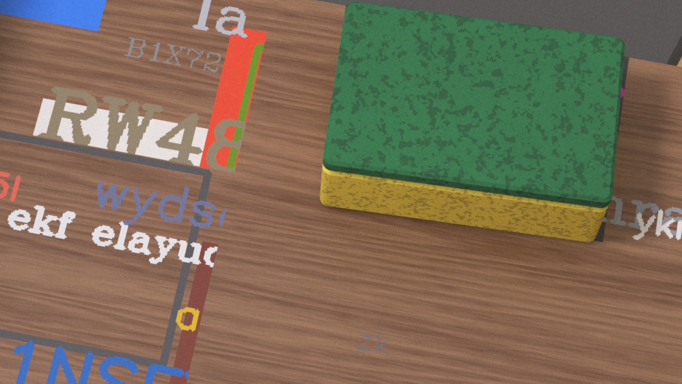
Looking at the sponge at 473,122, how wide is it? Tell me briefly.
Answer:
85 millimetres
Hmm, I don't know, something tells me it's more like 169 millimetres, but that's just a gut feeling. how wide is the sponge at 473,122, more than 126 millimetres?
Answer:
No
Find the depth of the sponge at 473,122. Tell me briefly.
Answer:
Around 589 millimetres.
